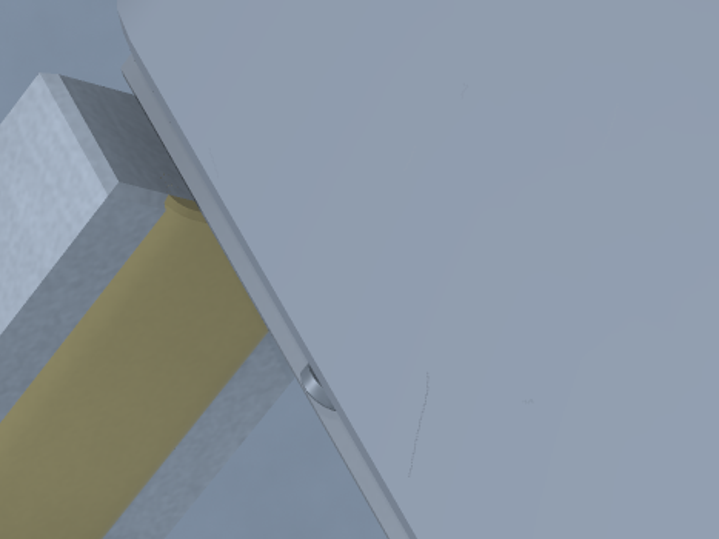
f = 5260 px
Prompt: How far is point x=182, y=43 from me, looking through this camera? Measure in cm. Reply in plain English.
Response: The camera is separated from point x=182, y=43 by 44.9cm.

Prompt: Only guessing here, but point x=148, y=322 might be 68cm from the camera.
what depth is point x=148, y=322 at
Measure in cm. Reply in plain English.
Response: Point x=148, y=322 sits 46.3cm from the camera.

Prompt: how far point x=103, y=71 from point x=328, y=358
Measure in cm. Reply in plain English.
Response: Point x=103, y=71 and point x=328, y=358 are 301.1cm apart.

